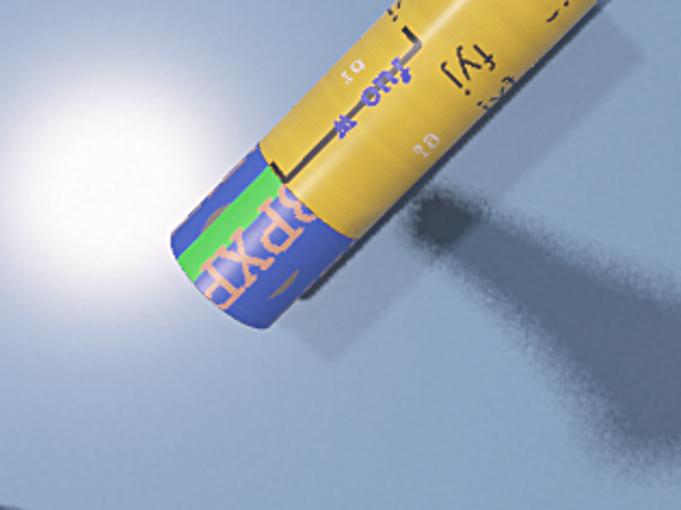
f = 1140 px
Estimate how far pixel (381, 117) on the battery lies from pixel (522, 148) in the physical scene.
3cm
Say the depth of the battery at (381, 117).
15.9cm
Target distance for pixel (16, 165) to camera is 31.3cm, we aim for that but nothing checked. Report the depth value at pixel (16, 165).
18.9cm
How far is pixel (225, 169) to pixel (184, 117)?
1cm
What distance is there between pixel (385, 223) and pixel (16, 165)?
6.1cm
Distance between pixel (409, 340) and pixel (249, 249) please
3.6cm
